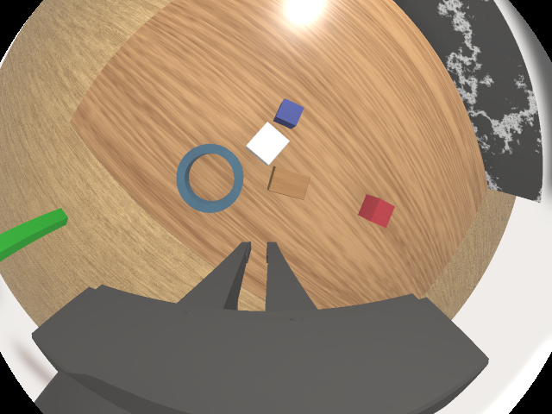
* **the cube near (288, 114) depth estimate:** 25.9 cm
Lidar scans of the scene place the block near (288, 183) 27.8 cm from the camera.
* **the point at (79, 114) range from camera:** 20.2 cm
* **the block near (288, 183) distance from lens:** 27.8 cm
